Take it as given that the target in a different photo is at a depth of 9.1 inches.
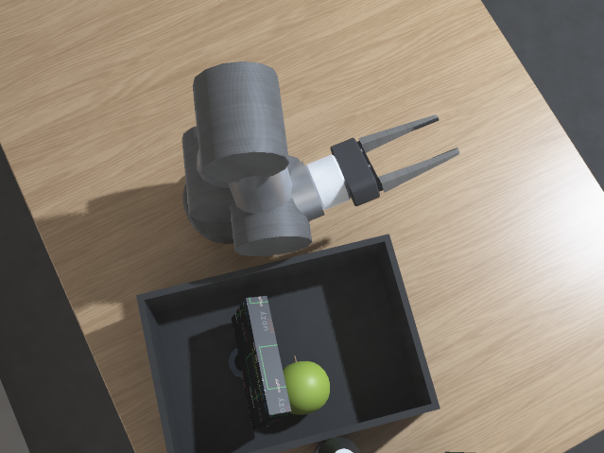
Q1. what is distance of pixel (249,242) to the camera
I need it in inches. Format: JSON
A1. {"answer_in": 43.8}

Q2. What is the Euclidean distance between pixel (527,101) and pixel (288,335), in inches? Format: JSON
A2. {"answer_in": 22.7}

